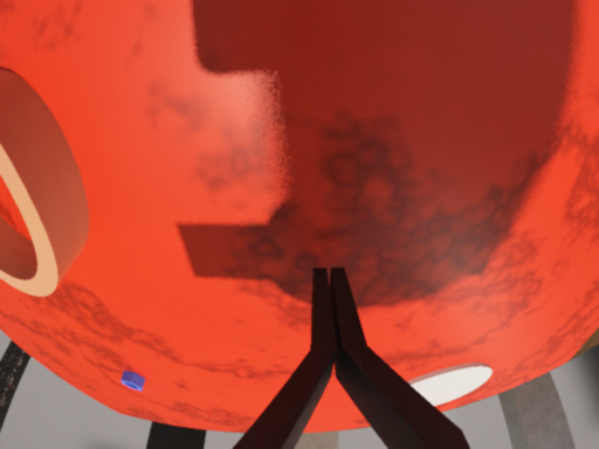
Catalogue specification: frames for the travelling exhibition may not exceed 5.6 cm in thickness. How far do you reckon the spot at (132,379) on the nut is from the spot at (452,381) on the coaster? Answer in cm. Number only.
25.7
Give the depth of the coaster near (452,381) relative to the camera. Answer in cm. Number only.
17.4
